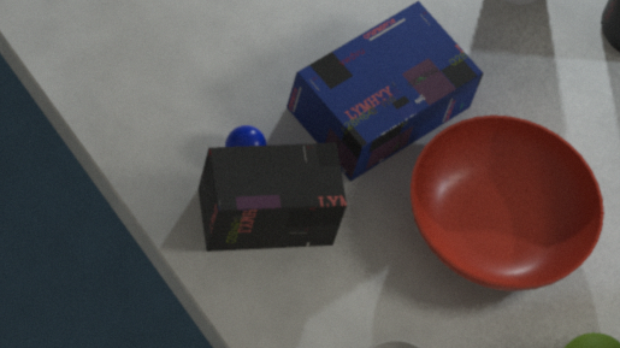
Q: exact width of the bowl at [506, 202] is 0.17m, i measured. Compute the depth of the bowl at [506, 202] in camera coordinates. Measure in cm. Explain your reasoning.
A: Real span ~ 17.0 cm (as stated)
Edge pixels: (411, 203), (602, 203)
Span in pixels = 602 - 411 = 191 px
Focal length ~ 2690 px
Distance from the camera = focal length * real span / span in pixels = 2690 * 17.0 / 191 = 239.4 cm
